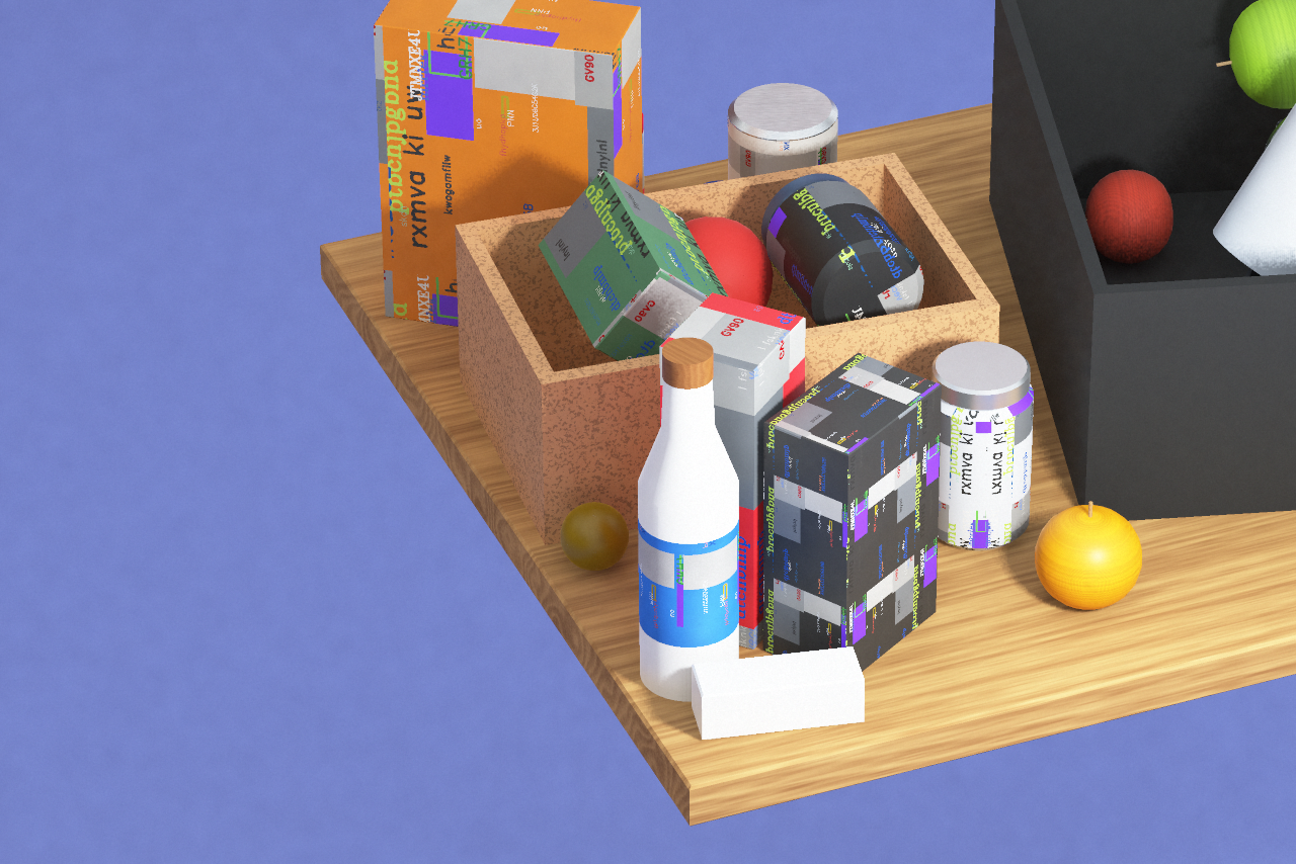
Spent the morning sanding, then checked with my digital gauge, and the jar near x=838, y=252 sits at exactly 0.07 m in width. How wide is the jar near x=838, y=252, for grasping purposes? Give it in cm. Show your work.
Actual size ≈ 7.0 cm (your figure)
There's nothing to calculate: the width is 7.0 cm.
